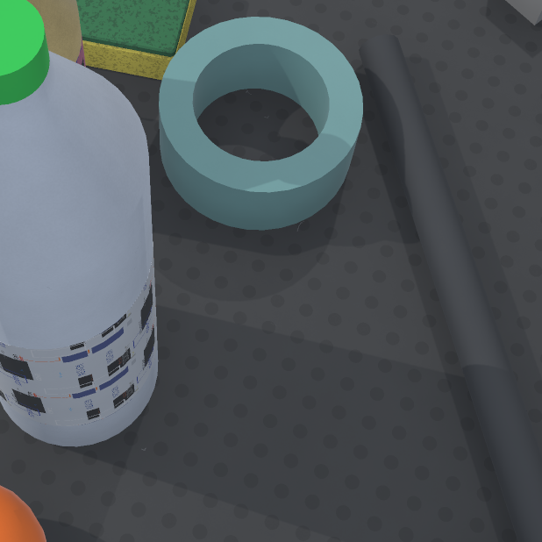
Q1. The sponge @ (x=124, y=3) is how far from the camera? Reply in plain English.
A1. The range from the camera to the sponge @ (x=124, y=3) is 67.9cm.

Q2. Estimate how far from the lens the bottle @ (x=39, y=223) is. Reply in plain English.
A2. The camera sees the bottle @ (x=39, y=223) at a depth of 37.5cm.

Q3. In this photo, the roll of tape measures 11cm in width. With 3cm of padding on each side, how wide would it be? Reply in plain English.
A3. Going by the figure you gave, it's 17cm.

